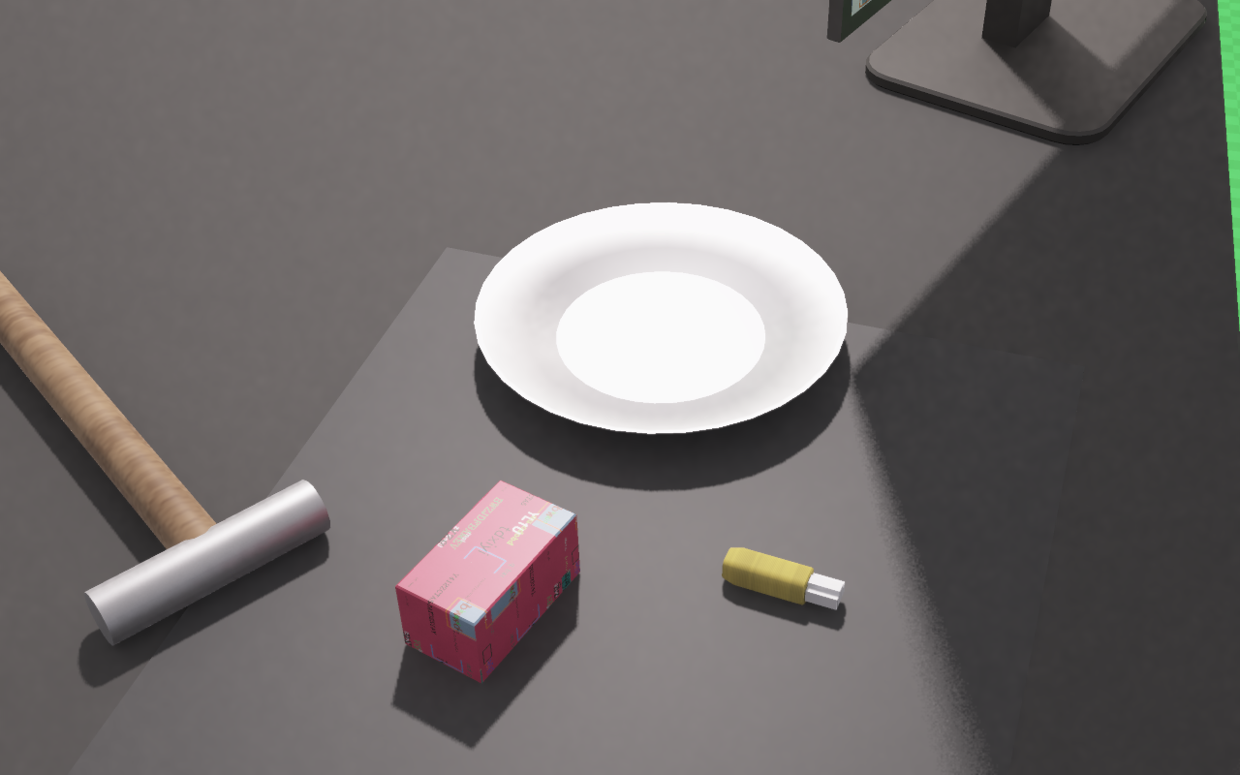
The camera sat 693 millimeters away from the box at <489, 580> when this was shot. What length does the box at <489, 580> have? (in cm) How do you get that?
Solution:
Distance from the camera ~ 69.3 cm (as stated)
Edge pixels: (423, 652), (553, 505)
Span in pixels = sqrt((553 - 423)**2 + (652 - 505)**2) = 196 px
Focal length ~ 1570 px
True span = distance from the camera * span in pixels / focal length = 69.3 * 196 / 1570 = 8.7 cm
